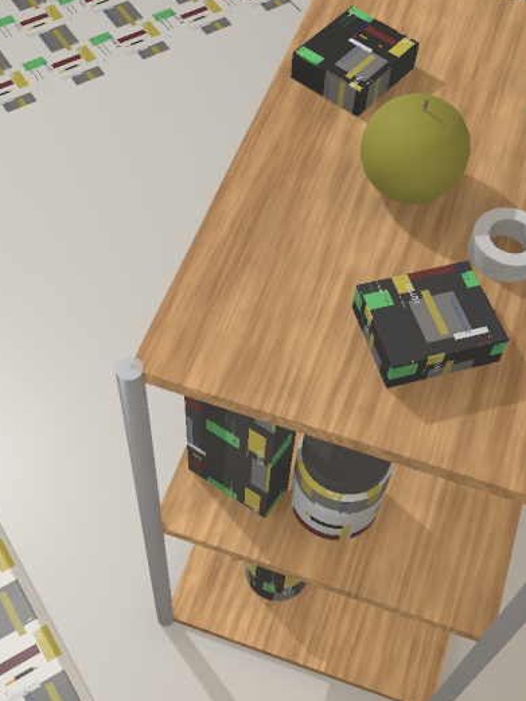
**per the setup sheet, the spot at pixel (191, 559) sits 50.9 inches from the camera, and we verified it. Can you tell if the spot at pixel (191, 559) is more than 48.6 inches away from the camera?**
yes

